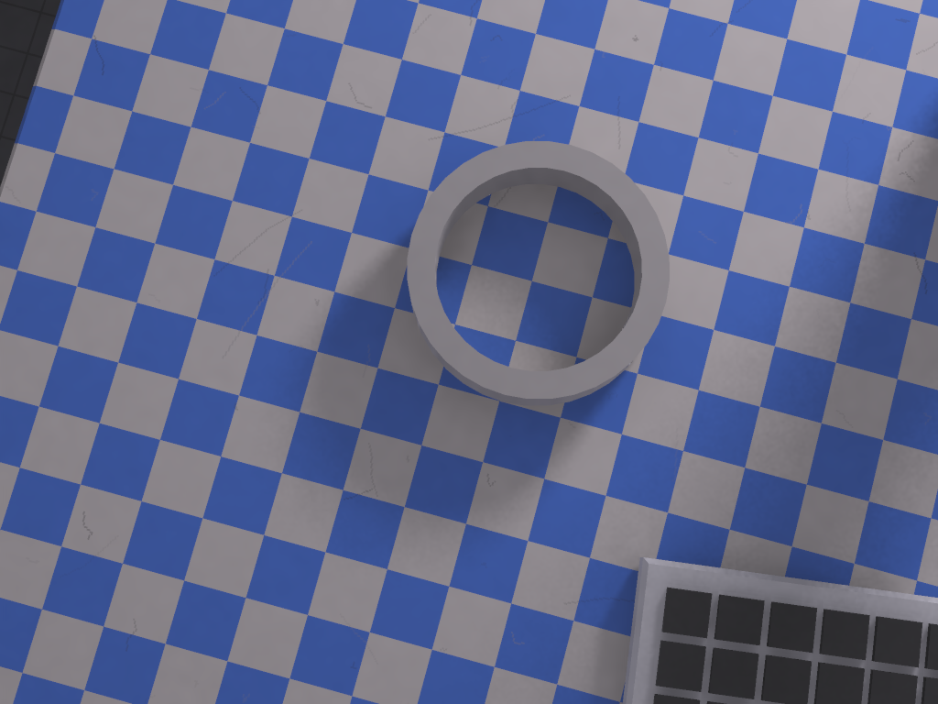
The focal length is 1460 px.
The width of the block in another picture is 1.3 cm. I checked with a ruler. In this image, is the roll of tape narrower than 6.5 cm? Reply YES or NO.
NO
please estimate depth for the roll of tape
That's 54.4 cm.
